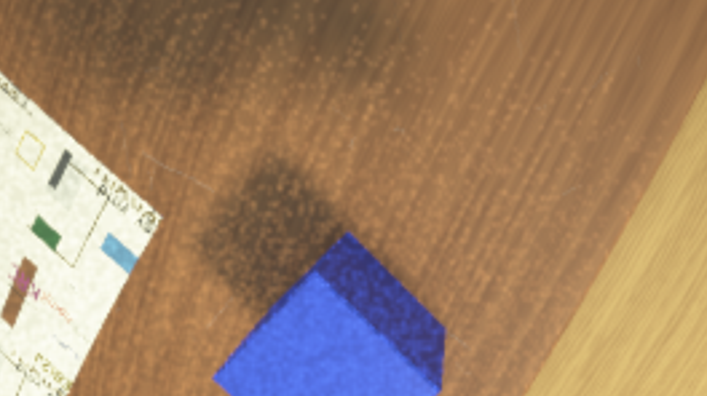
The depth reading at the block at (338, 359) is 163 mm.
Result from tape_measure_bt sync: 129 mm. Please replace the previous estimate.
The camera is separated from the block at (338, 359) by 129 mm.
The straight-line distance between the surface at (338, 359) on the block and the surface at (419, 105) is 68 mm.
